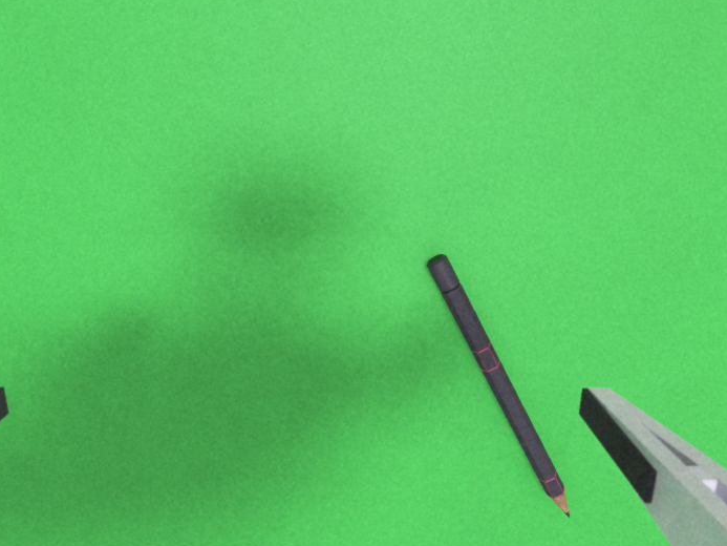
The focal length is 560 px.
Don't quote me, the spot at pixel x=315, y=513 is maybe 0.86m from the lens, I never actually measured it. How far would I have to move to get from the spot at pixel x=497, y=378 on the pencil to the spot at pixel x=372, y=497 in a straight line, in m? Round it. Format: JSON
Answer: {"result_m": 0.08}
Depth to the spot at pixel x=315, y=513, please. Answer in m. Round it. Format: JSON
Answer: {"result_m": 0.24}
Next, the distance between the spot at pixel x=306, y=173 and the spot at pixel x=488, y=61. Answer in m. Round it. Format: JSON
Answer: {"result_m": 0.07}
